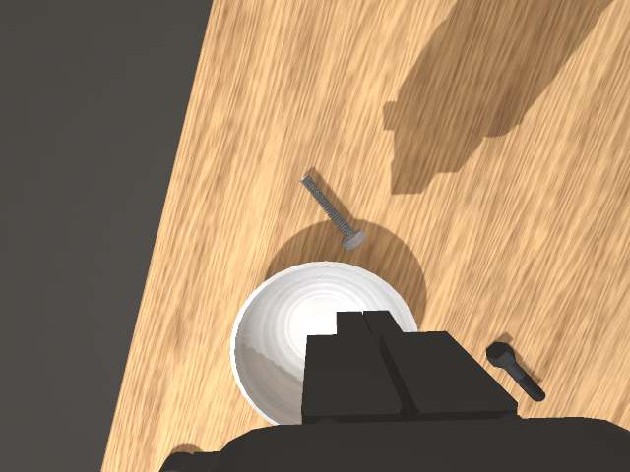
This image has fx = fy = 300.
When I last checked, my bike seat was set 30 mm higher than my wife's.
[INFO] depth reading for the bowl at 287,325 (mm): 254
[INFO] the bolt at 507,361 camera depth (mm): 241
